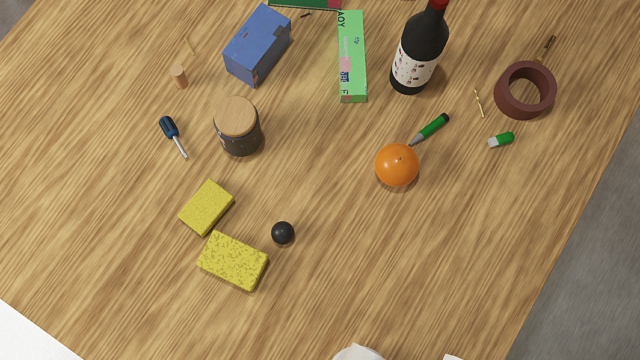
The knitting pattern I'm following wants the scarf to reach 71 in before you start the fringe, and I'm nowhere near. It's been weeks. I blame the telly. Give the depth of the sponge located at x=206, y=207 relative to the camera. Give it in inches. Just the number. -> 44.8
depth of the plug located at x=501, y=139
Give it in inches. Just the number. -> 47.4
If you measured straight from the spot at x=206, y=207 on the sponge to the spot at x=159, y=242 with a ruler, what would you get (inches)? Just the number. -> 4.4
